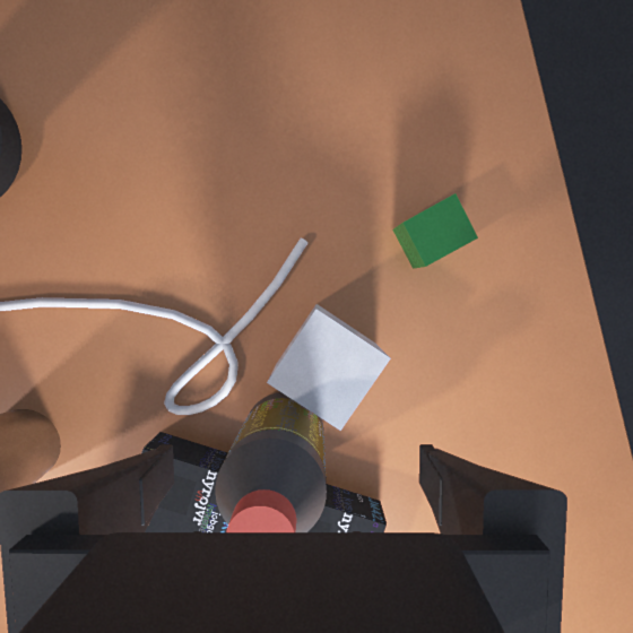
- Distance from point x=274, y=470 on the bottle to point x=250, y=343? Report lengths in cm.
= 11.3
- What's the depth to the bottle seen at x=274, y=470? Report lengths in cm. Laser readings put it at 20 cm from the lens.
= 20
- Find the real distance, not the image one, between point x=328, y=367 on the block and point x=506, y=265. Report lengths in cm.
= 16.7
